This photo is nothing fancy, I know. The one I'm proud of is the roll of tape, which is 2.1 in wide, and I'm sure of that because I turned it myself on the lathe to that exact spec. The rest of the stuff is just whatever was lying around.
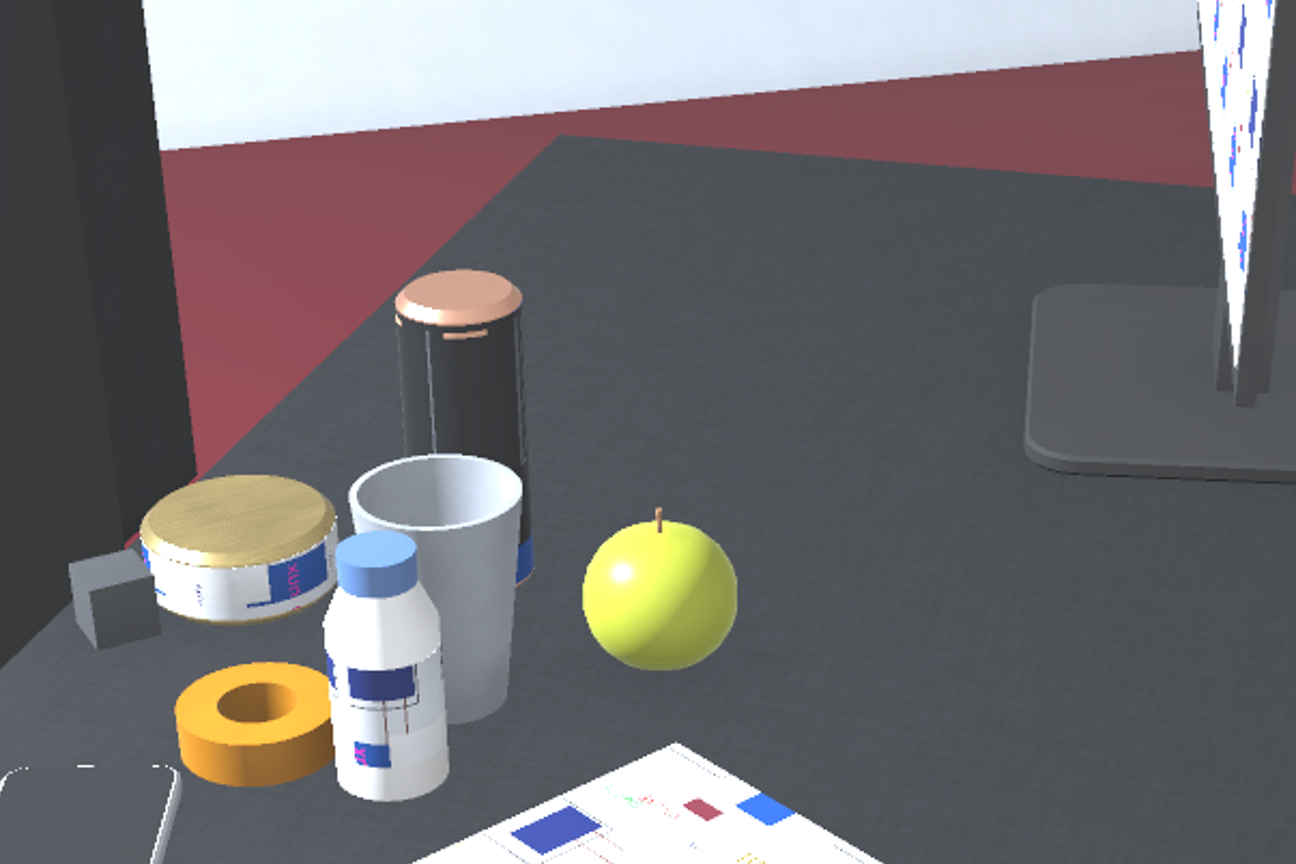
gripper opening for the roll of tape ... 2.1 in
